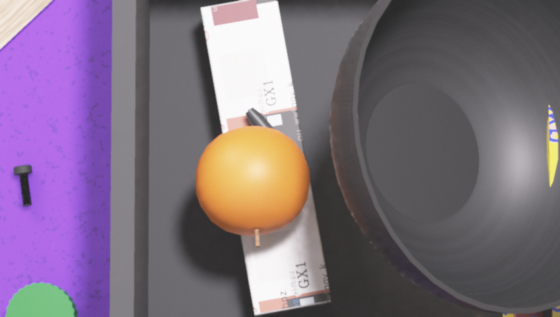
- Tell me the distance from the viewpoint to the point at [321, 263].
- 113.1 cm.
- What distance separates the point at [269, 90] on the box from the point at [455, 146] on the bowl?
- 12.6 cm.
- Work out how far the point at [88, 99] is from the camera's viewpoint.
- 118.5 cm.
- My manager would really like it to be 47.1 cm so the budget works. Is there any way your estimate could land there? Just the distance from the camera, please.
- 118.5 cm.
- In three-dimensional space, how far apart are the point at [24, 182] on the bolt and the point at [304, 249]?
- 18 cm.
